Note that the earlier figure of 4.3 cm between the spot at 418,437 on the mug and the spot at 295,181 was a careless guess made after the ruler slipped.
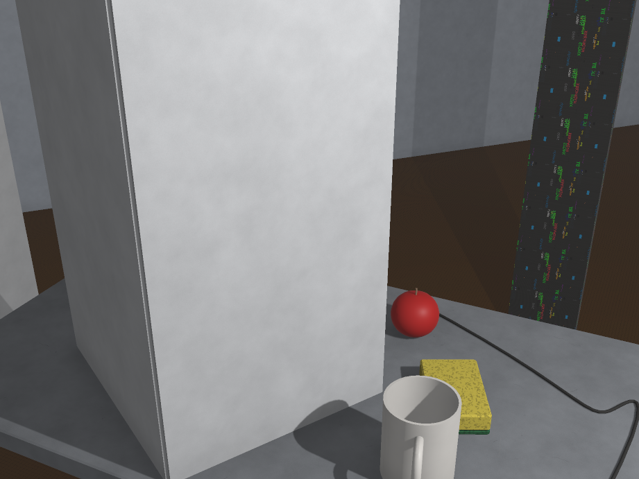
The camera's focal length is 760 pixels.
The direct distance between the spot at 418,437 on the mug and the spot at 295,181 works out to 29 cm.
